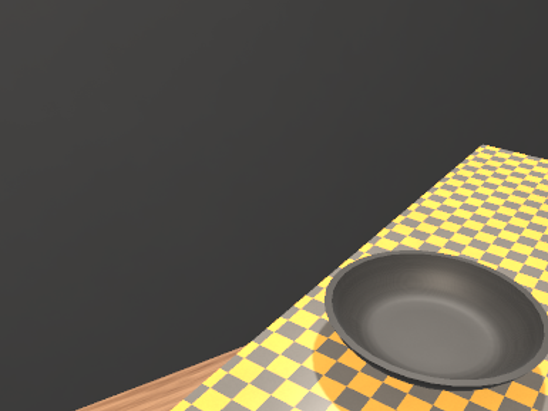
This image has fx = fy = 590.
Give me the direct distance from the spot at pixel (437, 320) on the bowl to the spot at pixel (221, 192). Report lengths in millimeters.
~416 millimeters
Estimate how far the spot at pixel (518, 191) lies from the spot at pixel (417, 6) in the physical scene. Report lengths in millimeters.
~374 millimeters
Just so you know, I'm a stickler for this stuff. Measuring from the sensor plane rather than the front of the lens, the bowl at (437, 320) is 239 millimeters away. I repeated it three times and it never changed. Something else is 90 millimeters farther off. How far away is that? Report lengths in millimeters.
329 millimeters
